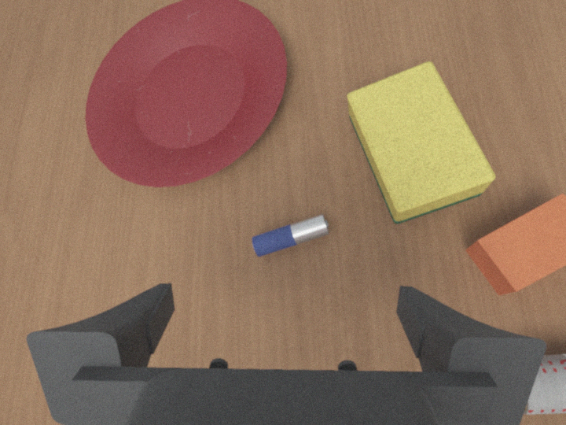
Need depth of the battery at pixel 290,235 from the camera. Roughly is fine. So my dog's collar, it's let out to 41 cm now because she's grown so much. 23 cm
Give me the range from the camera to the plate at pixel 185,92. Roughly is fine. 30 cm
